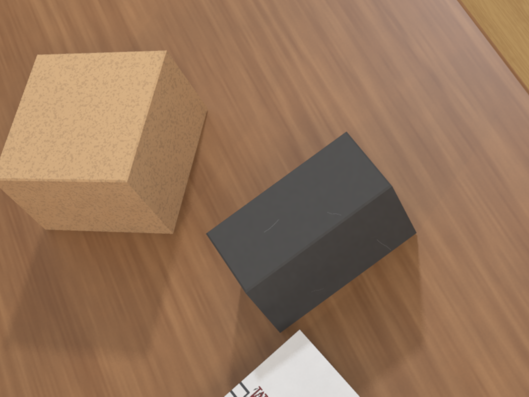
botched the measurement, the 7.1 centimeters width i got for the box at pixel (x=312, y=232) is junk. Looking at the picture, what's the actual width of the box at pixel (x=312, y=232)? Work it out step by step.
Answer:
Depth ≈ 47.5 cm
Opposite edges: (240, 285), (386, 178)
Apparent size = sqrt((386 - 240)^2 + (285 - 178)^2) = 181 px
Focal length ≈ 1150 px
Real size = depth * apparent size / focal length = 47.5 * 181 / 1150 = 7.5 cm
